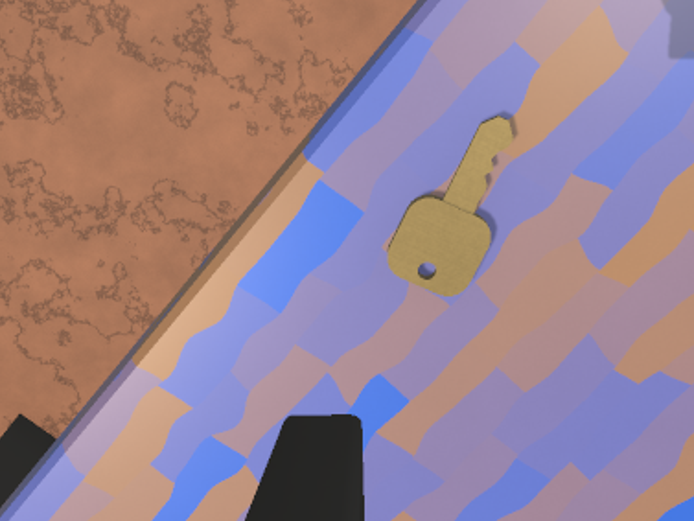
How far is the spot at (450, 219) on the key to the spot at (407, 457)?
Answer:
About 6 centimetres
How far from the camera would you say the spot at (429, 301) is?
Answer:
About 20.7 centimetres
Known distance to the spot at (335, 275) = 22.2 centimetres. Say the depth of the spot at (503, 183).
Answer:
About 21.4 centimetres
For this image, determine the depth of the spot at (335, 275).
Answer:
22.2 centimetres
